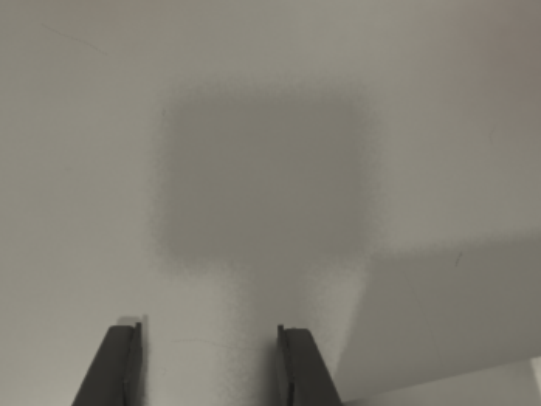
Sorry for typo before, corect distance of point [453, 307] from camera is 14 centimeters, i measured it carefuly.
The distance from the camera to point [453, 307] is 14 centimeters.
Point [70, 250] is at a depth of 13.3 centimeters.
